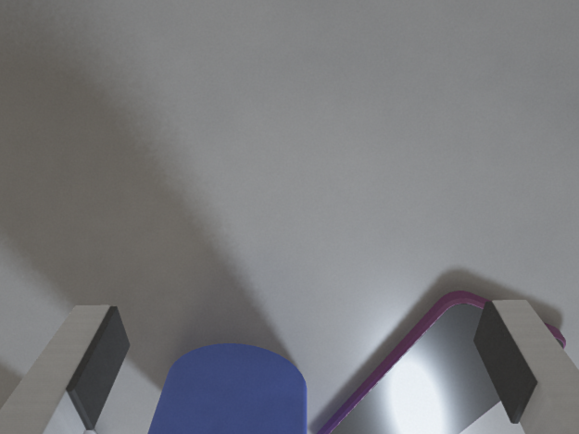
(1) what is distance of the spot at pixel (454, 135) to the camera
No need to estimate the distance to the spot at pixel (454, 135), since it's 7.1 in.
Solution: The depth is 7.1 in.
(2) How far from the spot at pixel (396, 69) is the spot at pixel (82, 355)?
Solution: It comes to 5.9 in.
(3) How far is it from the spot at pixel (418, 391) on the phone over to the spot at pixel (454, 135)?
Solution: Straight line: 6.9 in.
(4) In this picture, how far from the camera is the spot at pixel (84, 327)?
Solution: The depth is 4.7 in.
